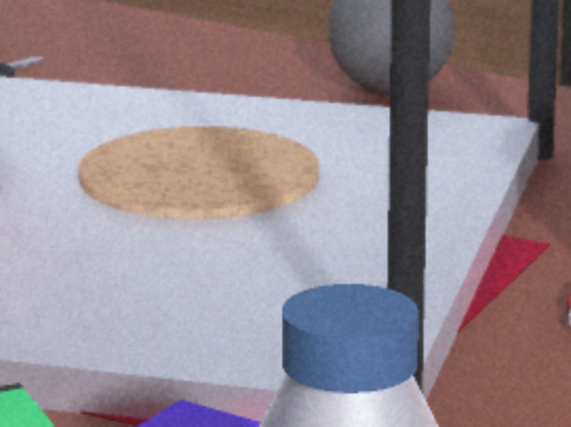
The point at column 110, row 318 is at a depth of 0.8 metres.
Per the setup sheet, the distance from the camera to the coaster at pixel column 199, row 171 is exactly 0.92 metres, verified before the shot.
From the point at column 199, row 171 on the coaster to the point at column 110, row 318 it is 0.13 metres.
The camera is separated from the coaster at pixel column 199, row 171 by 0.92 metres.
